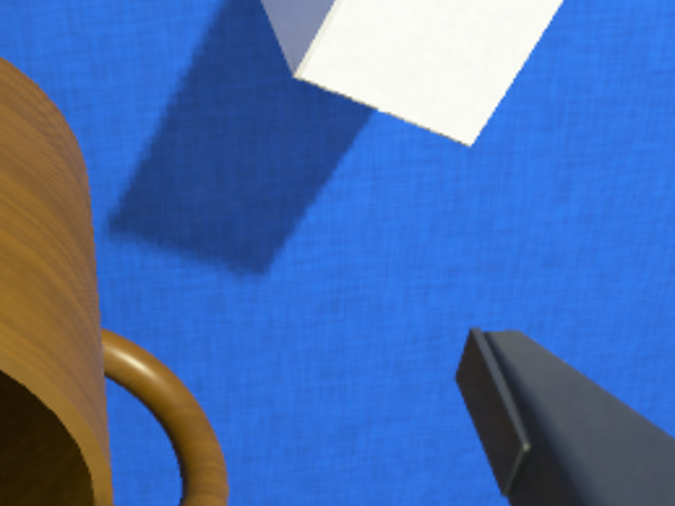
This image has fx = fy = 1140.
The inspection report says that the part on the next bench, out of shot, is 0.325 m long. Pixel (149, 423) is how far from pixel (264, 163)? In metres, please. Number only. 0.083
